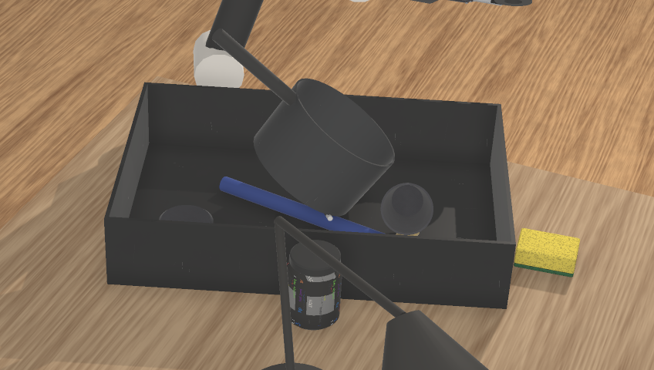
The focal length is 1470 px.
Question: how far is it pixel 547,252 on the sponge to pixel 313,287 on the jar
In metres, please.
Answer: 0.4 m

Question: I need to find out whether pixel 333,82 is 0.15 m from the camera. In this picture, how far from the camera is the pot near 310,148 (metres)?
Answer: 2.25 m

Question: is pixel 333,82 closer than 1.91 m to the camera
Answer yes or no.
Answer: no

